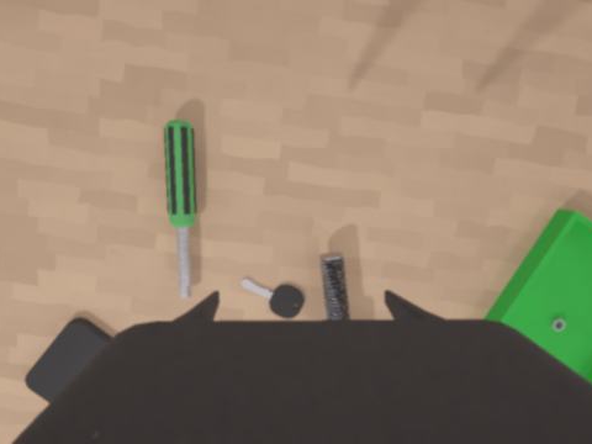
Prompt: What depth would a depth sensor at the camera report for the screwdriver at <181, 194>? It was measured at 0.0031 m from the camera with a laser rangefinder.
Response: That 0.0031 m doesn't fit this picture. I'd estimate 0.254 m.

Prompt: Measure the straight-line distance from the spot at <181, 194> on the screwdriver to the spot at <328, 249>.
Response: about 0.124 m

